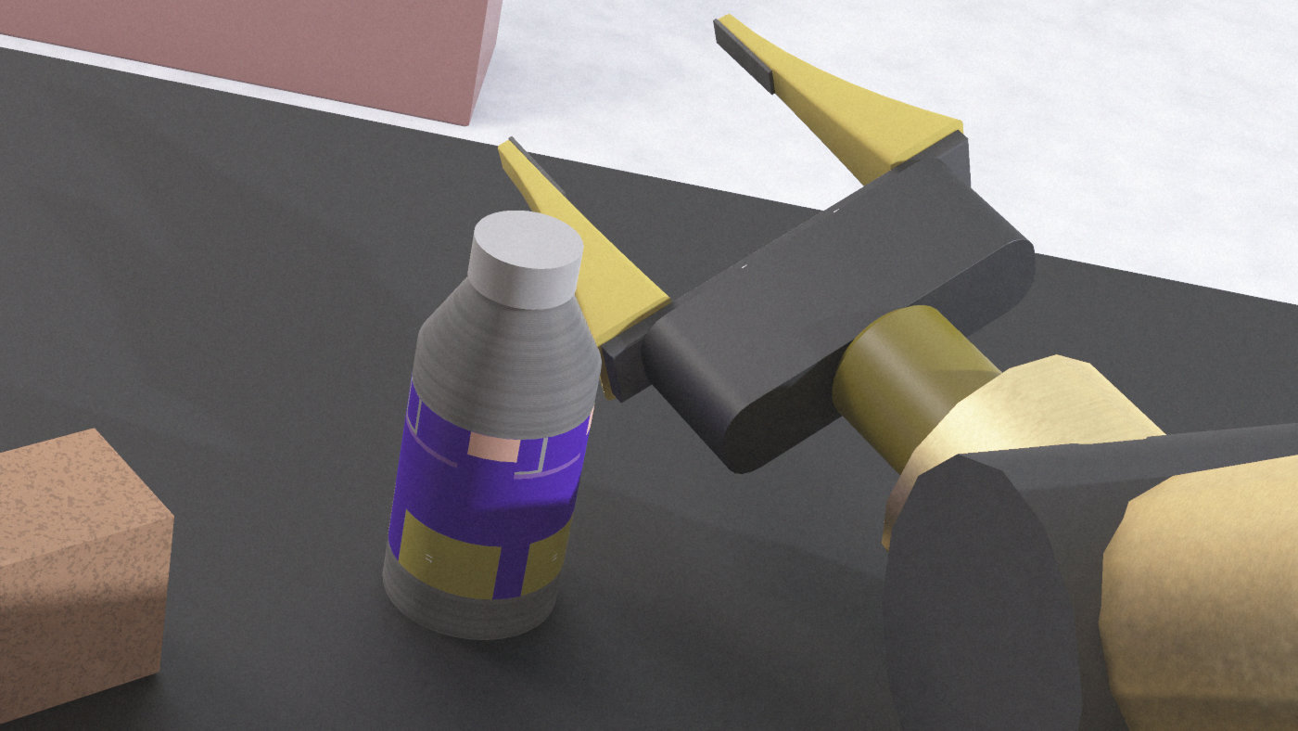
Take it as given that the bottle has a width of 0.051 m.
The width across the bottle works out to 0.051 m.
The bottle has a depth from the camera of 0.744 m.
